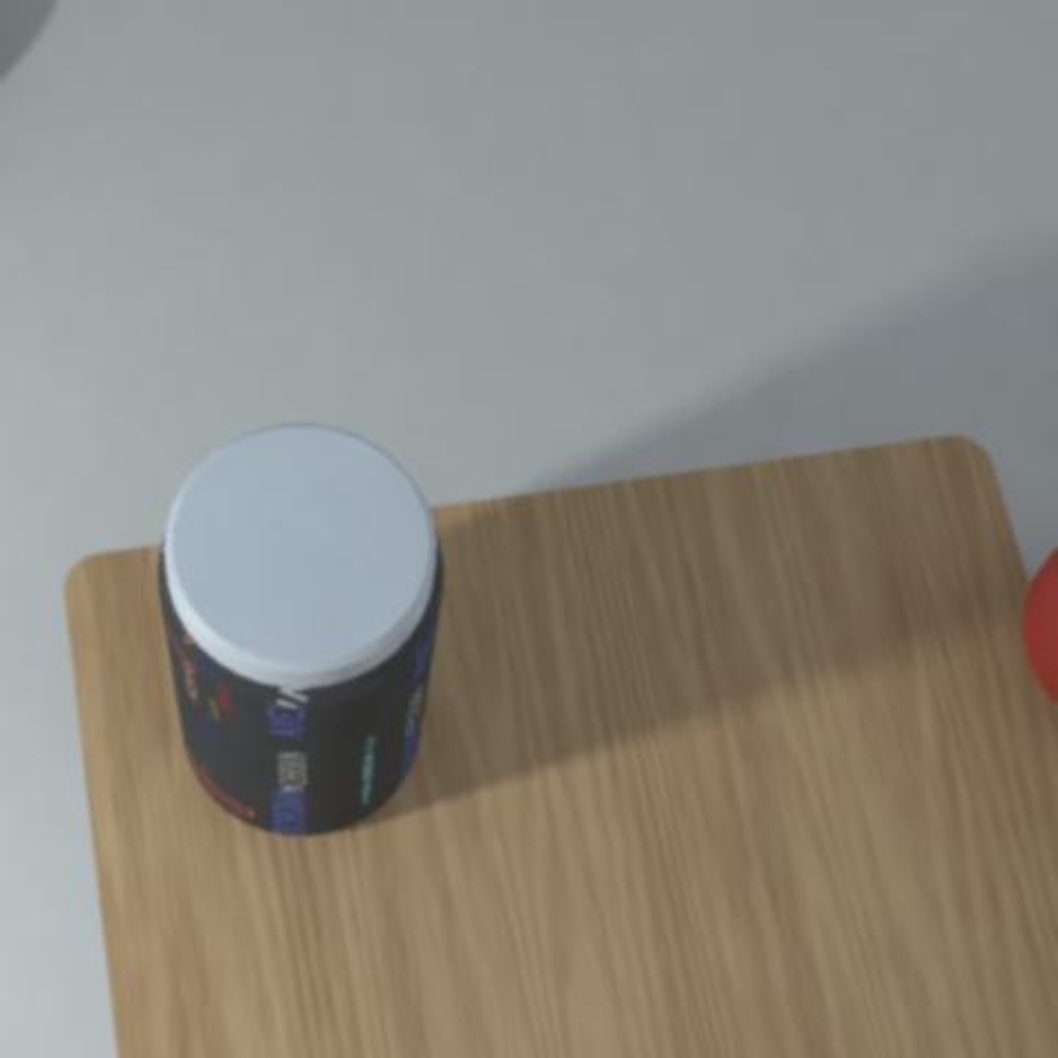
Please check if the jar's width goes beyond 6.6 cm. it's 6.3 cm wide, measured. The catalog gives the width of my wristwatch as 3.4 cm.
no

